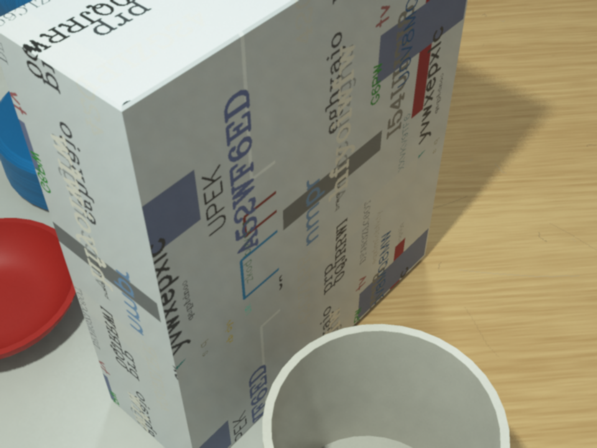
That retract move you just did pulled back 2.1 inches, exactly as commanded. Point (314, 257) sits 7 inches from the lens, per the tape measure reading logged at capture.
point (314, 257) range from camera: 7 inches.
